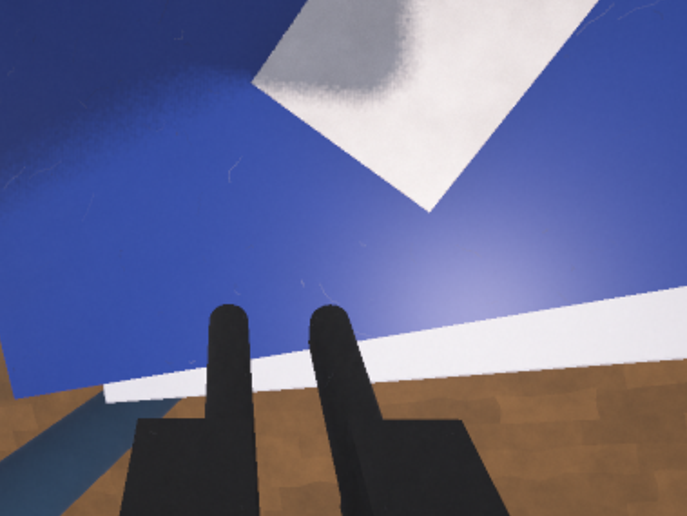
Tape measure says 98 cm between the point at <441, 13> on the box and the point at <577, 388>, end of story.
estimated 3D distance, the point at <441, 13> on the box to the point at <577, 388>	98 cm.
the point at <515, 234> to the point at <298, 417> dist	95.1 cm.
